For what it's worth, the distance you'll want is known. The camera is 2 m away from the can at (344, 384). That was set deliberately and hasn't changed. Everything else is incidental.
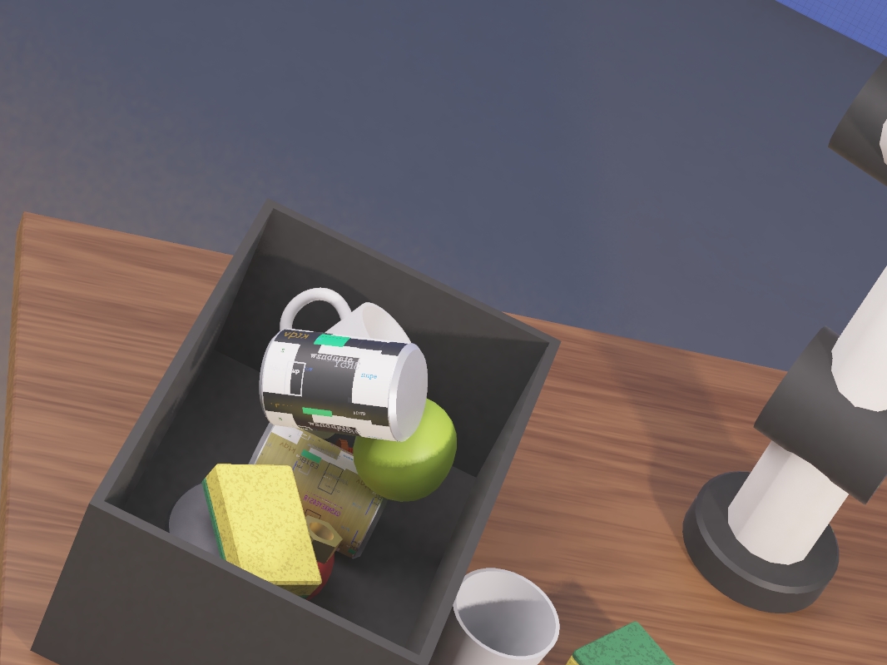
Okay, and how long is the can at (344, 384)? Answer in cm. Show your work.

Depth ≈ 200.0 cm (as stated)
Endpoints: (260, 374), (426, 395)
Size in pixels = √((426 − 260)² + (395 − 374)²) = 167 px
Focal length ≈ 2740 px
Physical size = depth × size in pixels ÷ focal length = 200.0 × 167 ÷ 2740 = 12.2 cm
